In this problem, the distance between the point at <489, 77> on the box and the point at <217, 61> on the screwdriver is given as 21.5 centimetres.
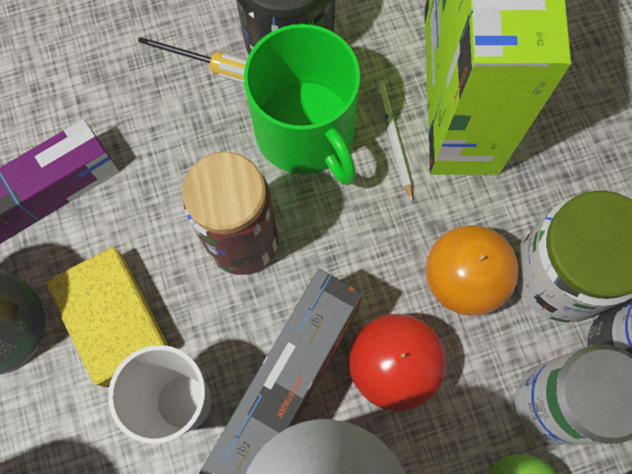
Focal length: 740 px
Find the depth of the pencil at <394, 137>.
51.3 centimetres.
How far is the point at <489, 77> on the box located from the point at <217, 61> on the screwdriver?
It's 21.5 centimetres, as stated.
